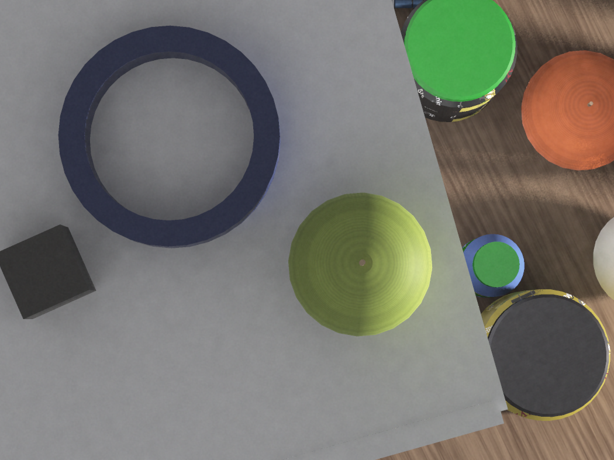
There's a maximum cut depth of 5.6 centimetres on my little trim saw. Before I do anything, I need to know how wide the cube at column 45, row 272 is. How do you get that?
Depth ≈ 90.8 cm
Edges: (9, 288), (81, 256)
Apparent size = √((81 − 9)² + (288 − 256)²) = 79 px
Focal length ≈ 2040 px
Actual size = depth × apparent size / focal length = 90.8 × 79 / 2040 = 3.5 cm
